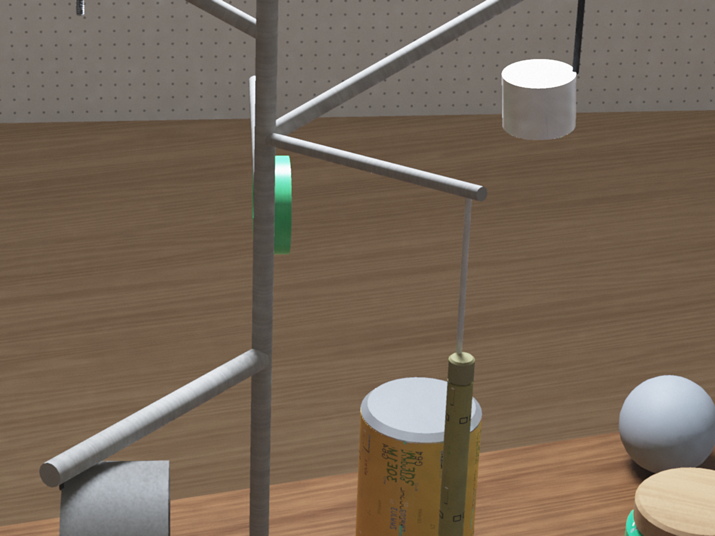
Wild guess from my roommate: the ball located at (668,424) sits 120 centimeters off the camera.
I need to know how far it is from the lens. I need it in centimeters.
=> Somewhere near 141 centimeters.
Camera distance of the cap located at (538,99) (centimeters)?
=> Its depth is about 109 centimeters.
